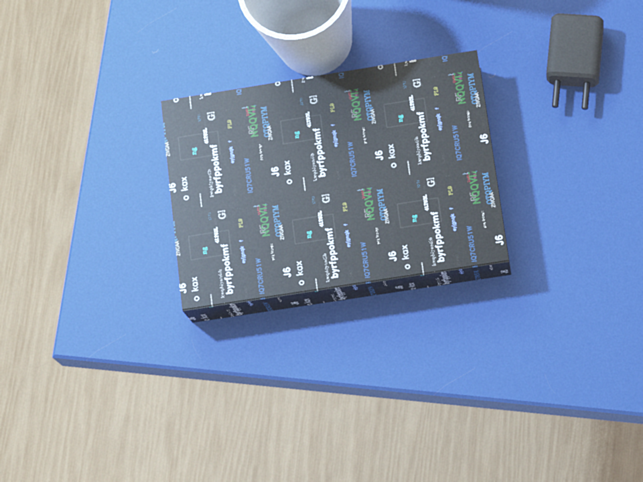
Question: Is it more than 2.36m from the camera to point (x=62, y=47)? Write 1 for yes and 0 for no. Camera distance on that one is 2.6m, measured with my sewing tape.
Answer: 1

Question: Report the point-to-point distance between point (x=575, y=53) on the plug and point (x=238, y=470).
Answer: 1.04m

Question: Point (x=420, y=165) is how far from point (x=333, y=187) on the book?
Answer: 0.06m

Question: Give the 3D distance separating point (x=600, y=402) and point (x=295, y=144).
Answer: 0.29m

